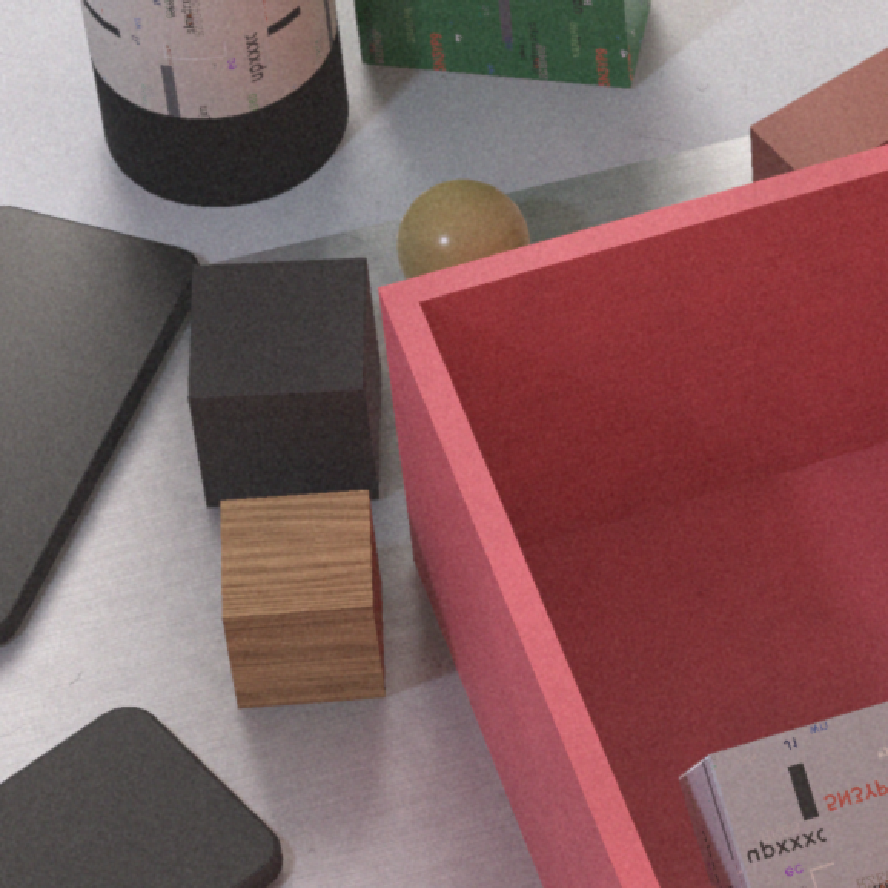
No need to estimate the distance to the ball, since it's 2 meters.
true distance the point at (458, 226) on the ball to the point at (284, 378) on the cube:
0.1 meters
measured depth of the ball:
2 meters
